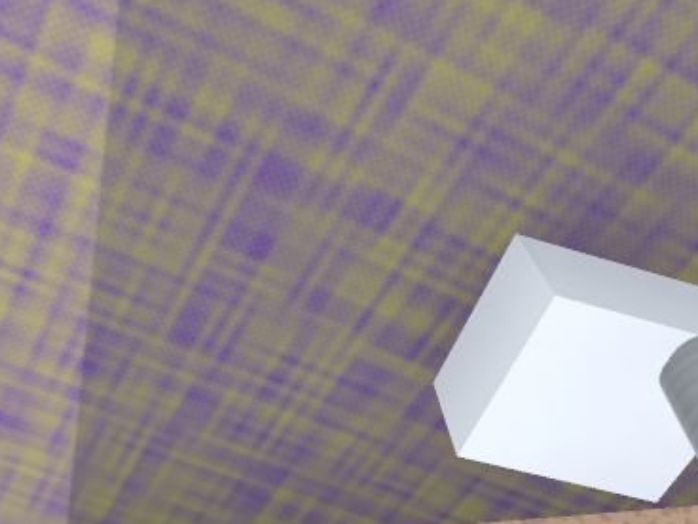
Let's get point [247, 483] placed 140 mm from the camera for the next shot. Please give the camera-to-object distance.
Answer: 146 mm
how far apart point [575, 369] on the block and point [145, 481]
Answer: 81 mm
